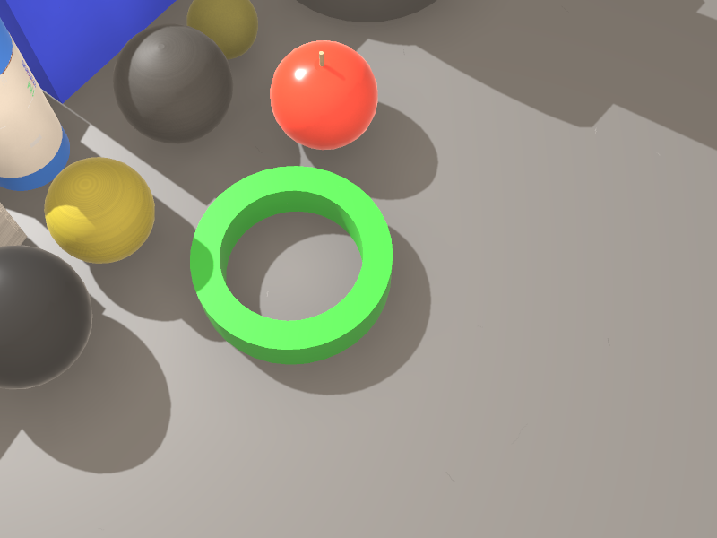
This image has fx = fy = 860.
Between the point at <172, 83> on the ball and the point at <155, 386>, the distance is 16 cm.
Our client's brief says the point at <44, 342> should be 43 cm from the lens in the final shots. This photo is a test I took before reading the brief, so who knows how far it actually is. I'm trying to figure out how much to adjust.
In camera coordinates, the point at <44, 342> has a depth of 40.3 cm.
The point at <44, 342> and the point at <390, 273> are 17.3 cm apart.
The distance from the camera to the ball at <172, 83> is 45.7 cm.
